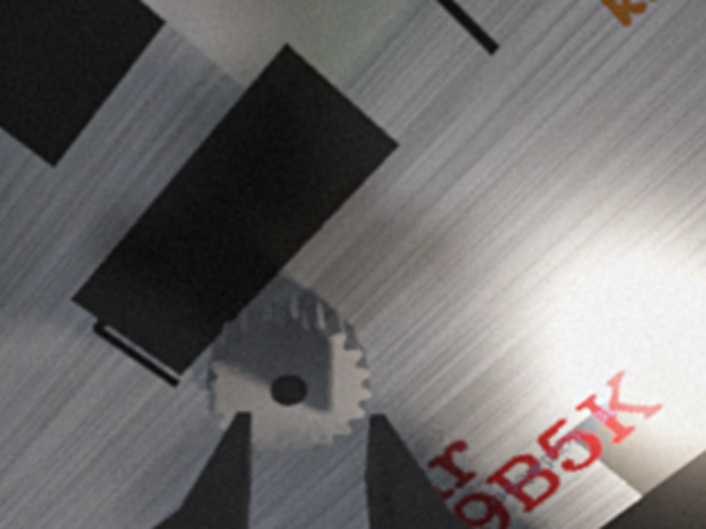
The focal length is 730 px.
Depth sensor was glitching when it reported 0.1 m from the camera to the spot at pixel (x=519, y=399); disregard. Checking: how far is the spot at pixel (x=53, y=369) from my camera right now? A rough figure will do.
0.15 m
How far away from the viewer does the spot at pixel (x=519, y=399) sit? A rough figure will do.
0.17 m
